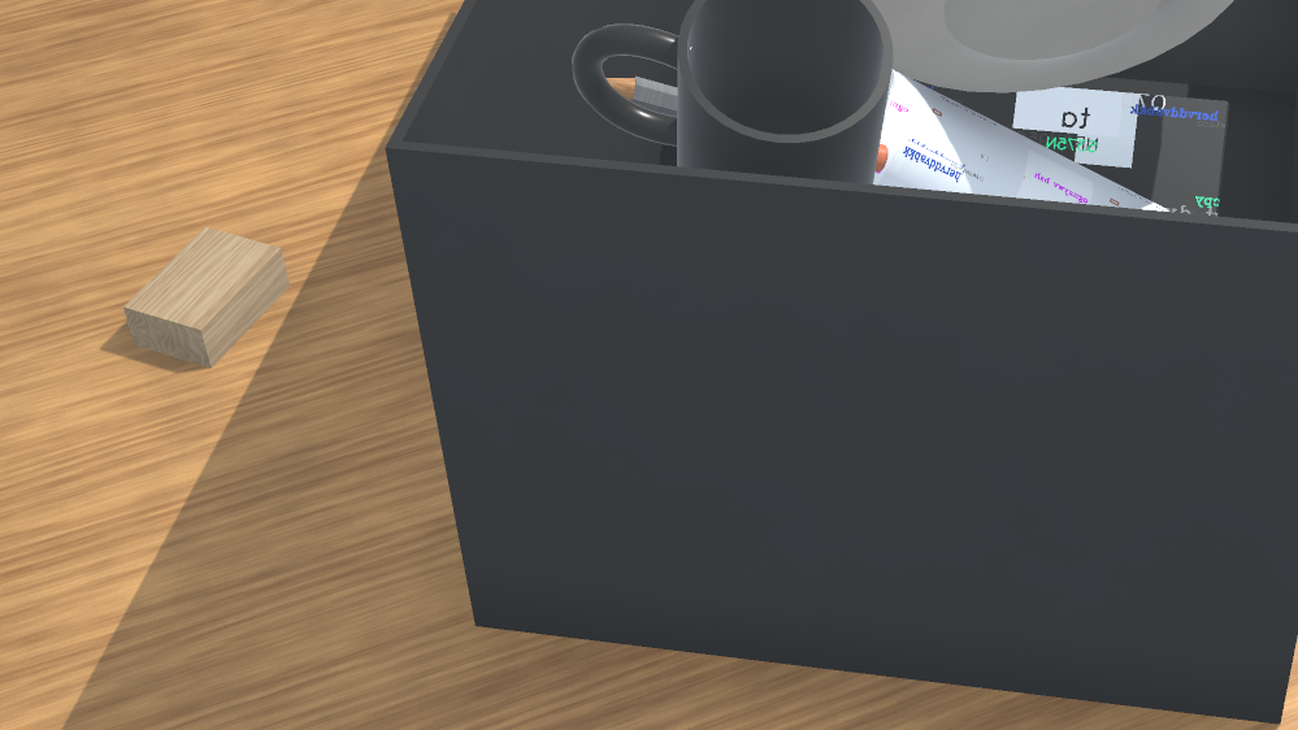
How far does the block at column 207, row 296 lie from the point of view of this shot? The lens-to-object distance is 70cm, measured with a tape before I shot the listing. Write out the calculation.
Depth = 70.0 cm (given)
No estimate is needed, so the answer is 70.0 cm.
